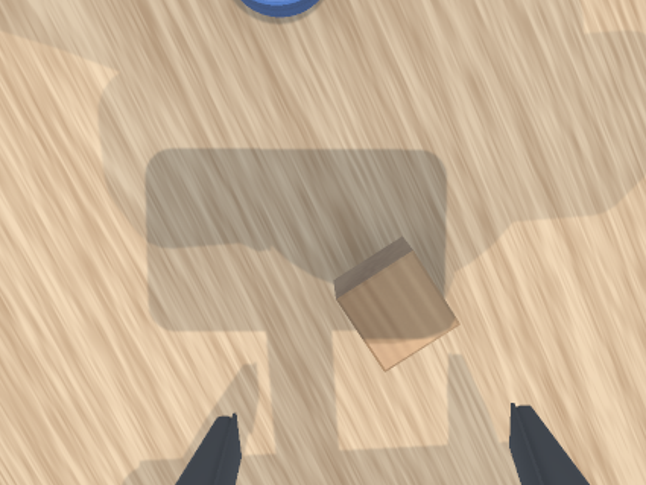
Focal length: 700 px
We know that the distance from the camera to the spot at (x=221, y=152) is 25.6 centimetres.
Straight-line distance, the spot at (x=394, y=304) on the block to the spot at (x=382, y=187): 4.8 centimetres.
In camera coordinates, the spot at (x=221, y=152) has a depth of 25.6 centimetres.
